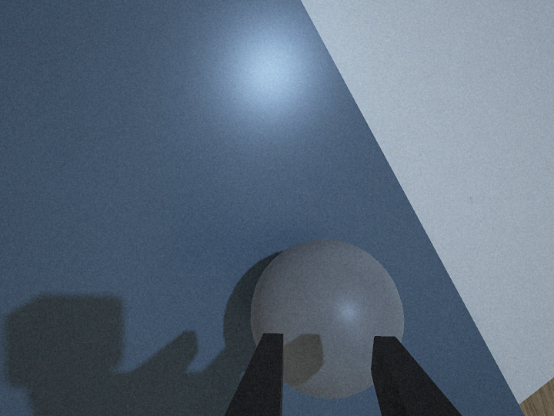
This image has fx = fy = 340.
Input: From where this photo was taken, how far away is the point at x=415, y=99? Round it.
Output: Seen from the camera, the point at x=415, y=99 lies at a depth of 0.2 m.
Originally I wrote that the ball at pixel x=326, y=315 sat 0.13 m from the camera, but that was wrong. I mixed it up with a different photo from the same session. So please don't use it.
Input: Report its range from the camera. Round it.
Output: Along the camera's viewing axis, the ball at pixel x=326, y=315 is 0.12 m out.
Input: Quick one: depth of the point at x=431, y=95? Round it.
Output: The scene depth at the point at x=431, y=95 is 0.2 m.
